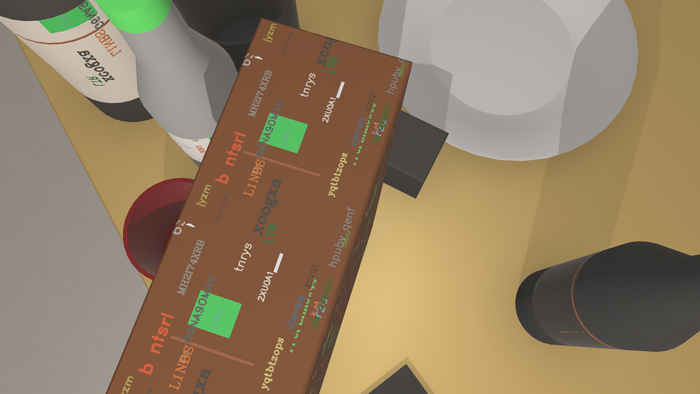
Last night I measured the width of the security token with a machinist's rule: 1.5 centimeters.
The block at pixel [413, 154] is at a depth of 39.9 centimeters.
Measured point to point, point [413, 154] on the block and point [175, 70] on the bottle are 18.9 centimeters apart.
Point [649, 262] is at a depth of 26.4 centimeters.
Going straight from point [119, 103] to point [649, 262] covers 38.7 centimeters.
